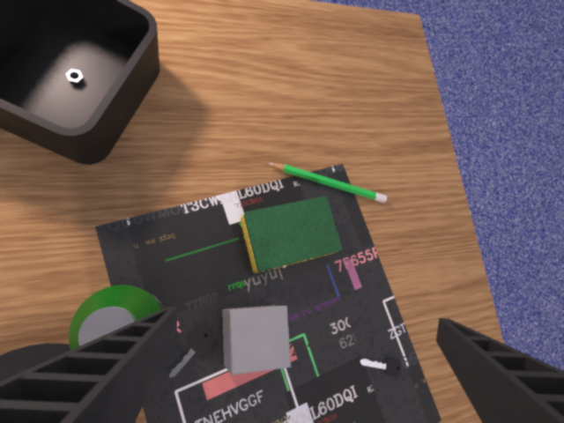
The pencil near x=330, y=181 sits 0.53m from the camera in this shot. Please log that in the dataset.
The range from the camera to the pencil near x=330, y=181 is 0.53m.
